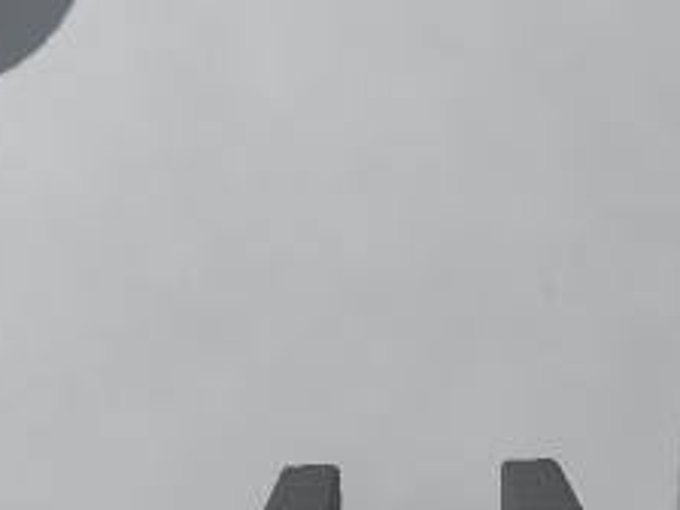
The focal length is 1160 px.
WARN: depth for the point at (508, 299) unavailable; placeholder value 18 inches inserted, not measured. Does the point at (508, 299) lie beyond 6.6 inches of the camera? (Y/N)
Y
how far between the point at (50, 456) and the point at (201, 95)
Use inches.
Approximately 3.6 inches
